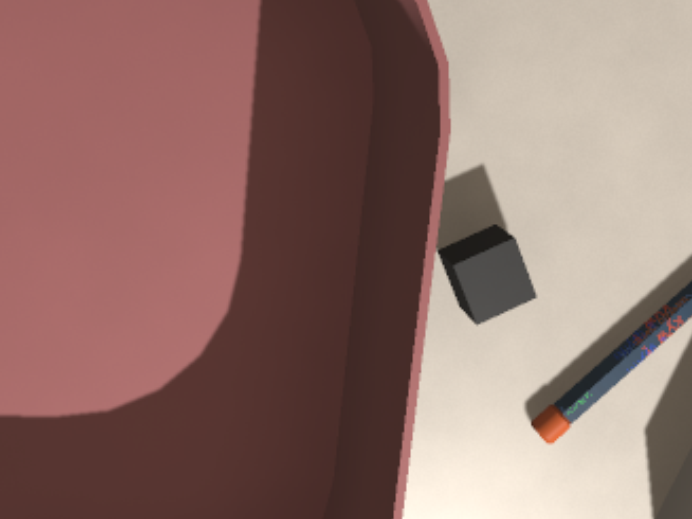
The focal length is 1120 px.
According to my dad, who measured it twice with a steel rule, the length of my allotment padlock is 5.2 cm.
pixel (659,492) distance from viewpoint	37.9 cm
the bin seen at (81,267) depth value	32.7 cm
